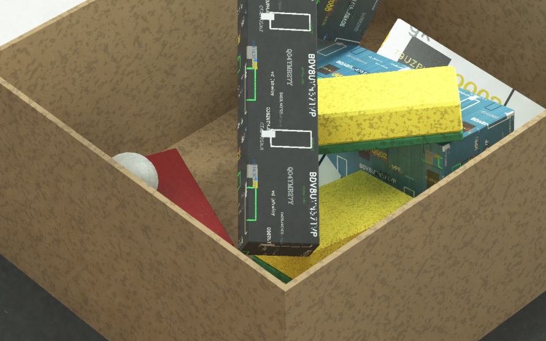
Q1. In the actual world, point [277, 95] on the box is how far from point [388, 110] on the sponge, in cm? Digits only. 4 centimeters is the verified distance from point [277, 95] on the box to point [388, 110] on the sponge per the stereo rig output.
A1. 4

